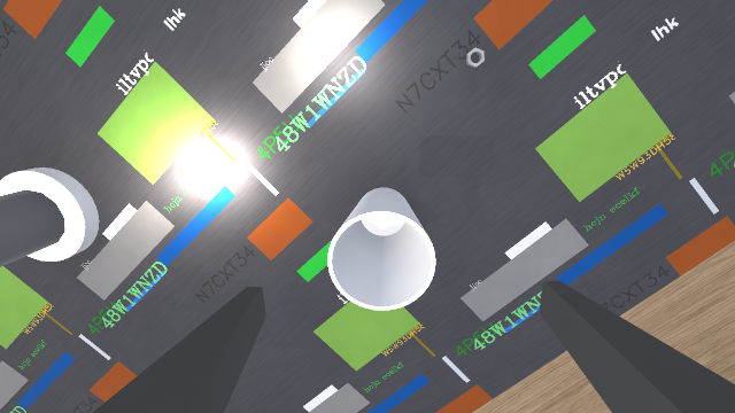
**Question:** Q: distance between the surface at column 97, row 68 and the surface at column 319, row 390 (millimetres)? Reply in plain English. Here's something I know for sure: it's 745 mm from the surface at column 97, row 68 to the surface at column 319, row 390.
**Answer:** The stated value is 745 mm.

